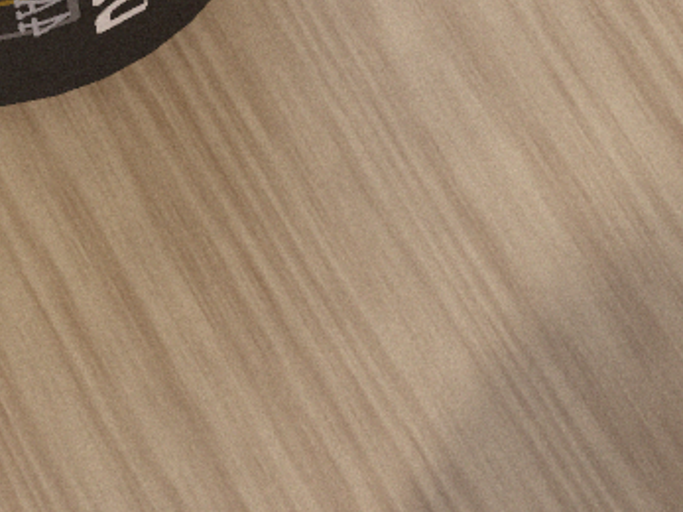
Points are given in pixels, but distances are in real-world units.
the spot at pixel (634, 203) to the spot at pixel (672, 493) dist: 5 cm.
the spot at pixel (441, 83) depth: 48 cm.
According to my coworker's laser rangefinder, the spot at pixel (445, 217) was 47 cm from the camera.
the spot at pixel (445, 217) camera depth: 47 cm.
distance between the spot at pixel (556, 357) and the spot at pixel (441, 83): 5 cm.
